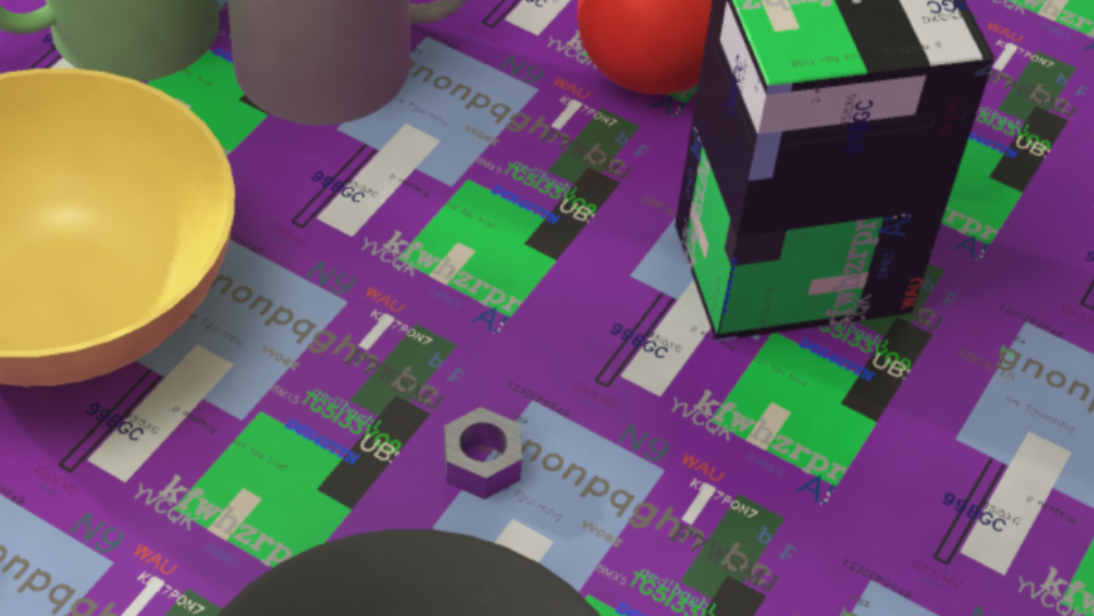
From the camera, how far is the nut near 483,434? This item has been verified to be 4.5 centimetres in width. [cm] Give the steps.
True size ≈ 4.5 cm (your figure)
Endpoints: (444, 455), (520, 450)
Size in pixels = √((520 − 444)² + (455 − 450)²) = 76 px
Focal length ≈ 1980 px
Depth = focal length × true size / size in pixels = 1980 × 4.5 / 76 = 117.2 cm
